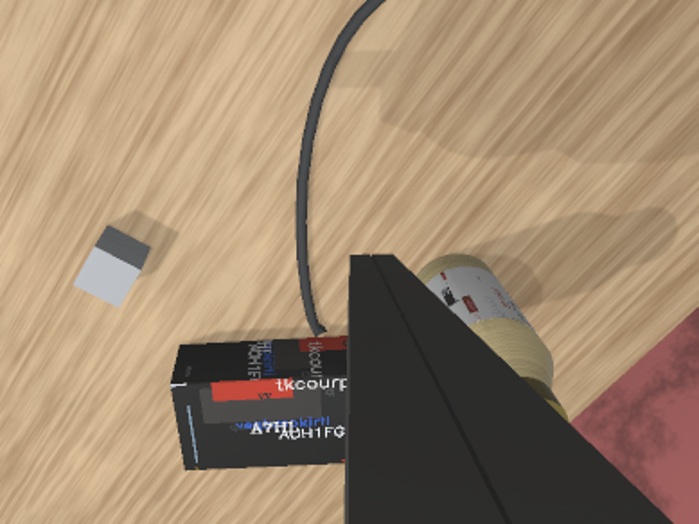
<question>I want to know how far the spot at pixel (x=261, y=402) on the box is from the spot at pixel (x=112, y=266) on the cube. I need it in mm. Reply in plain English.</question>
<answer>I get 110 mm.</answer>
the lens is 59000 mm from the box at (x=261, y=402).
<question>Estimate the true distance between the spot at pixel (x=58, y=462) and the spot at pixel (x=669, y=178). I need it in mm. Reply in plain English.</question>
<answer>404 mm or so.</answer>
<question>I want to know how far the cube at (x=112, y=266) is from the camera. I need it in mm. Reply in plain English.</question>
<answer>Approximately 283 mm.</answer>
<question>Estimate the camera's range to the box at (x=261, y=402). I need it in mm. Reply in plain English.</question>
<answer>Roughly 322 mm. The 59000 mm figure must have the wrong number or unit.</answer>
